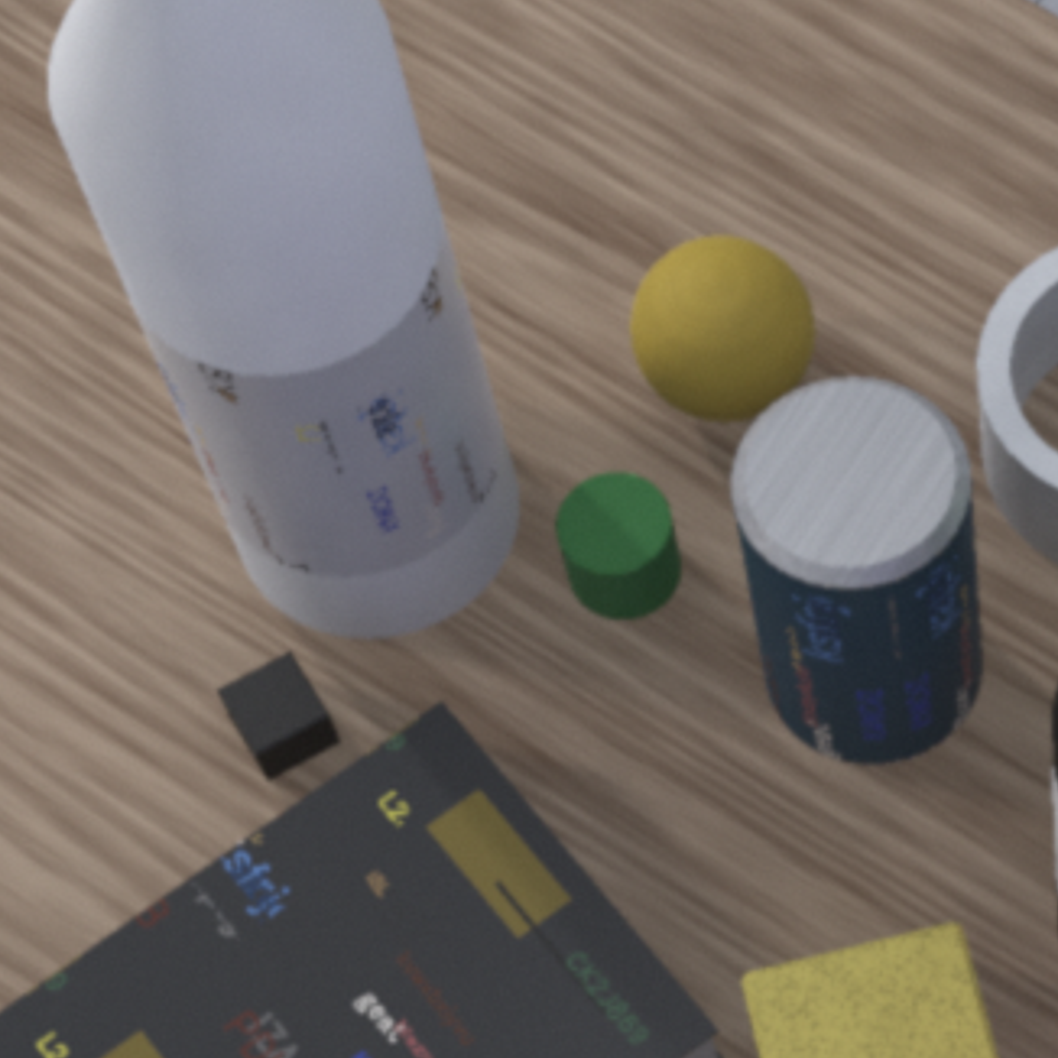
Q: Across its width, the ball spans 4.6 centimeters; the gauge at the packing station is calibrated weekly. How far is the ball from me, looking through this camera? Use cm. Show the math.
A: Real size ≈ 4.6 cm, as given
Edges: (631, 327), (812, 327)
Apparent size = 812 - 631 = 181 px
Focal length ≈ 3950 px
Distance = focal length × real size / apparent size = 3950 × 4.6 / 181 = 100.4 cm
